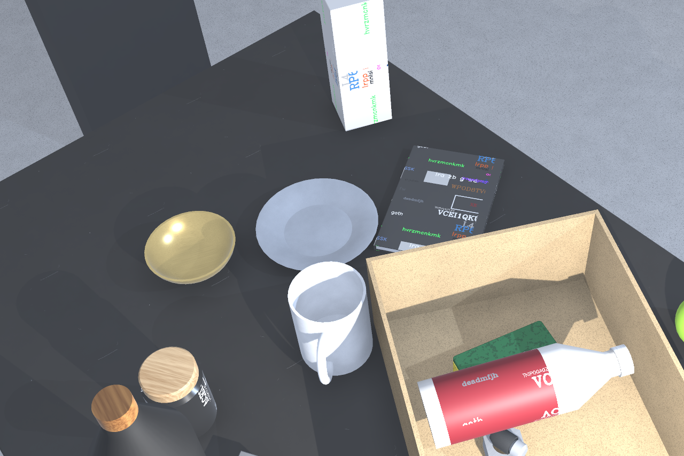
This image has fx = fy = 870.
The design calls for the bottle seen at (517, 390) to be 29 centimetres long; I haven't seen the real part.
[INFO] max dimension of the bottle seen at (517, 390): 21 centimetres
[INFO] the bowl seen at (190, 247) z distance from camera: 113 centimetres
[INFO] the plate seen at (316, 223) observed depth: 114 centimetres
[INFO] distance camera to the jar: 89 centimetres
